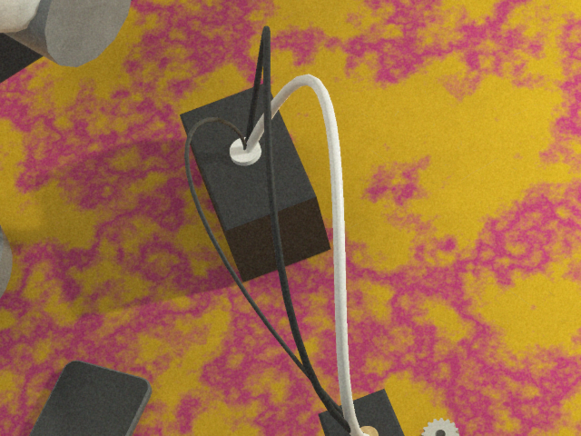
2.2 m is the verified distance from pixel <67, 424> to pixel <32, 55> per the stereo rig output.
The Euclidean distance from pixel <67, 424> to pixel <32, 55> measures 2.2 m.
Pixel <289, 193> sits 2.16 m from the camera.
